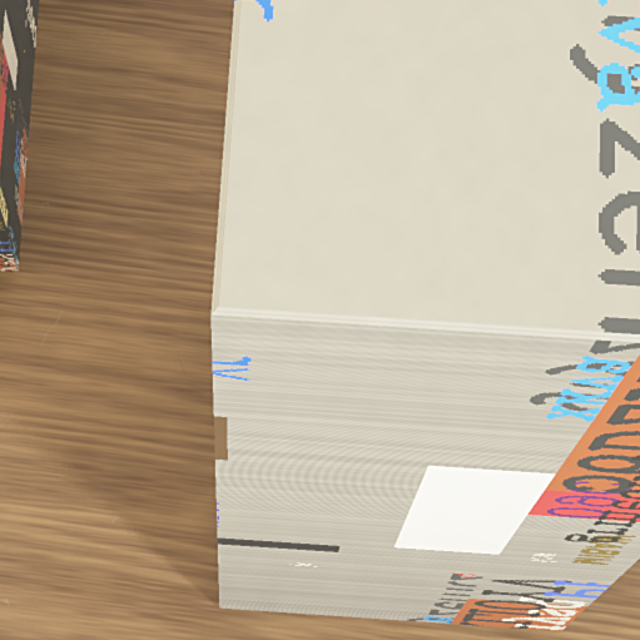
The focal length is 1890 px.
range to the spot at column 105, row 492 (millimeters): 393
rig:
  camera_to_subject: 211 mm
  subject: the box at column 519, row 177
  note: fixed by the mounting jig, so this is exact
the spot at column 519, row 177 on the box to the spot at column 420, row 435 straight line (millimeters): 49
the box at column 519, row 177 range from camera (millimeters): 211
